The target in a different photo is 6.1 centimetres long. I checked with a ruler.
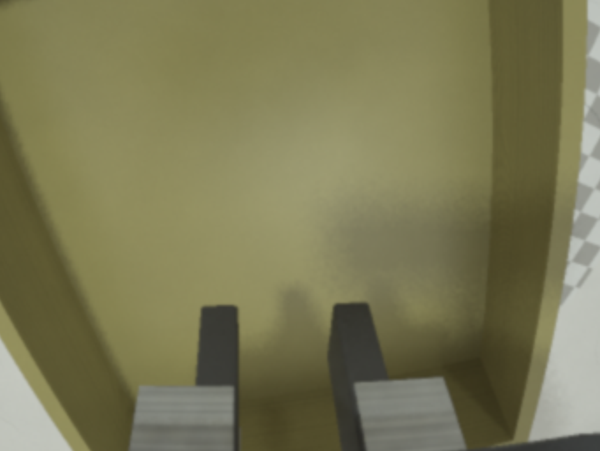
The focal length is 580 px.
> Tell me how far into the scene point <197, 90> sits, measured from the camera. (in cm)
Looks like 18.2 centimetres.
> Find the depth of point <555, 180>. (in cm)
Around 15.6 centimetres.
